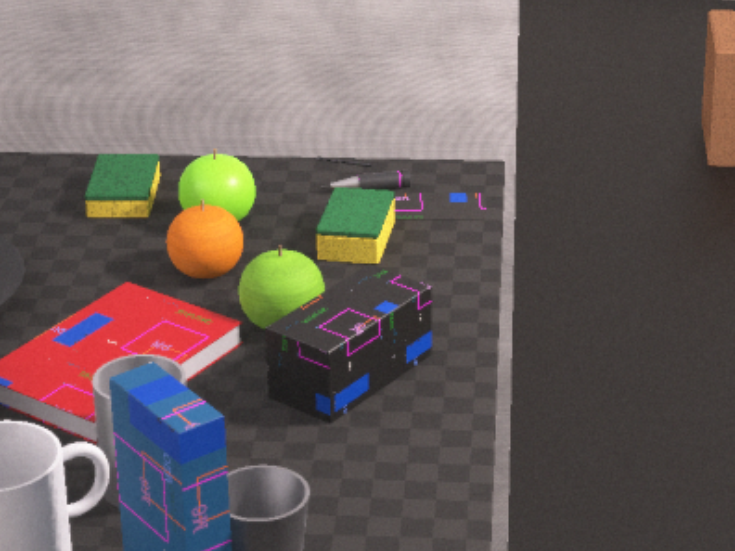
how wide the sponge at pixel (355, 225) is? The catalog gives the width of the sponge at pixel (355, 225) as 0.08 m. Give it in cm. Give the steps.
True size ≈ 8.0 cm (from the question)
So the width is 8.0 cm.
